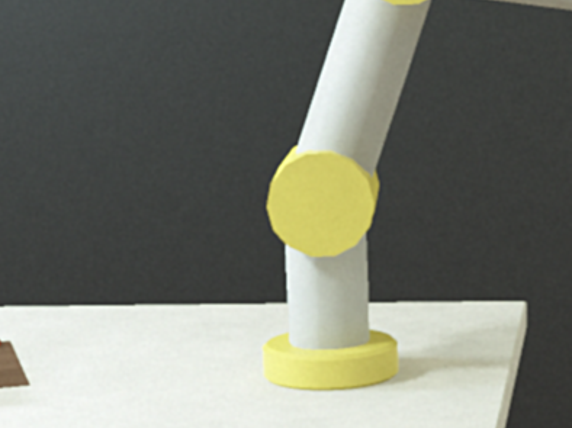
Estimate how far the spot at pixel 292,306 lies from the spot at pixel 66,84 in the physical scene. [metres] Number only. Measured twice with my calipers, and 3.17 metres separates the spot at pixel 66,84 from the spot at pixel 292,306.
3.17

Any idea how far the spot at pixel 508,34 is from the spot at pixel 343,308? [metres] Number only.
3.14

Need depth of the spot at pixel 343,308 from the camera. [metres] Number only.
2.98

